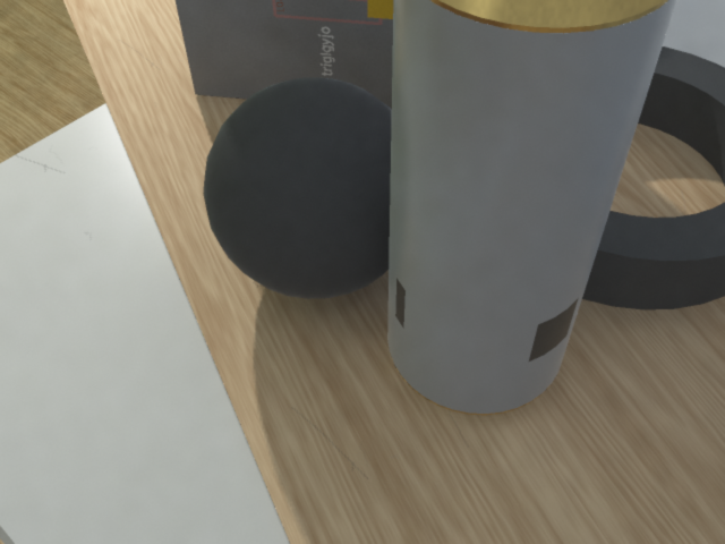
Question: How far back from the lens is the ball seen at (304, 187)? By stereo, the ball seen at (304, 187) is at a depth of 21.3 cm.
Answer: 21.3 cm

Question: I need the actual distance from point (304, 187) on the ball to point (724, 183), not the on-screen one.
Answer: About 16.6 cm

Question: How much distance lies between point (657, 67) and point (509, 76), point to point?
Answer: About 18.3 cm

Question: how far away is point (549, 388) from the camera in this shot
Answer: About 23.9 cm

